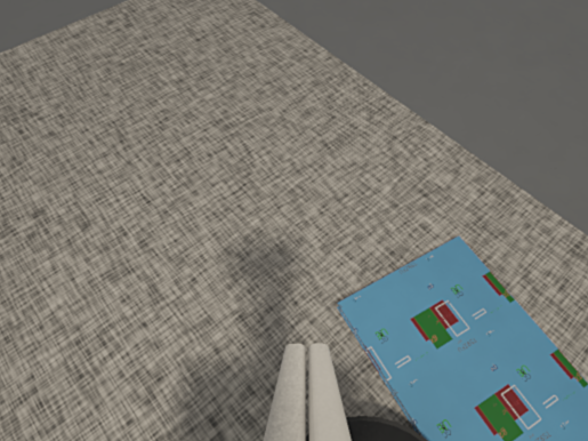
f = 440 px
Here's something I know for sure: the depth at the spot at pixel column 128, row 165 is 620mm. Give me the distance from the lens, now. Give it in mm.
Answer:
620mm.
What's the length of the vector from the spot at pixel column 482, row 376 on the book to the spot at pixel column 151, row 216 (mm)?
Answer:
429mm.
